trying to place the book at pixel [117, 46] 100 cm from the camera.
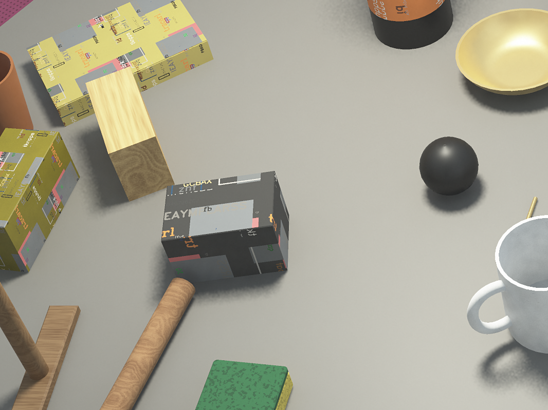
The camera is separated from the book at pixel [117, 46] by 162 cm.
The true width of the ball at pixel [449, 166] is 6 cm.
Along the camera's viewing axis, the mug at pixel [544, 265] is 129 cm out.
